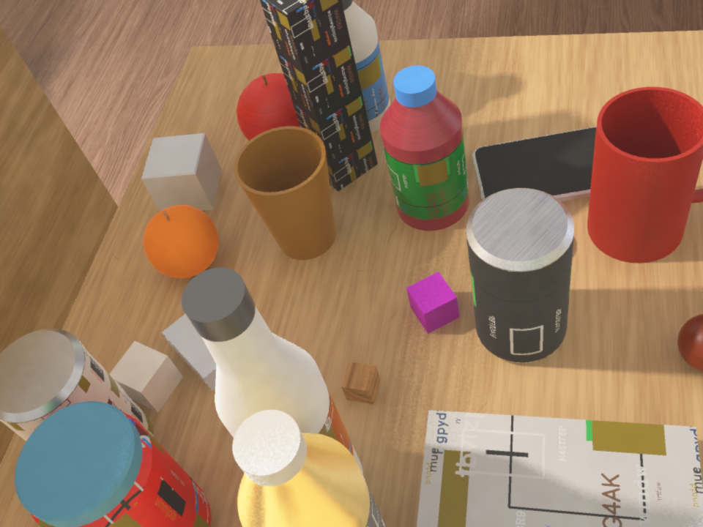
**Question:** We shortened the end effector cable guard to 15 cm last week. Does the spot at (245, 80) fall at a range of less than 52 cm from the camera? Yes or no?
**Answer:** no

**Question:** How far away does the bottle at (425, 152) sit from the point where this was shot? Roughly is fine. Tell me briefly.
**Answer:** Somewhere near 57 cm.

